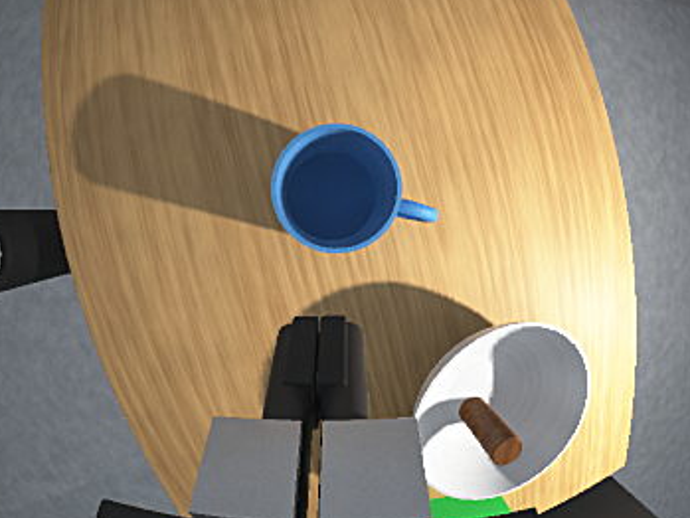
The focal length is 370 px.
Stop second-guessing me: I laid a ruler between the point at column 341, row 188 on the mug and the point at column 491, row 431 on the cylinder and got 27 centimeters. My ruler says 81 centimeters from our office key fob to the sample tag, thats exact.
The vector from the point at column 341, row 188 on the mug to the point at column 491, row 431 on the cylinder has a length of 27 centimeters.
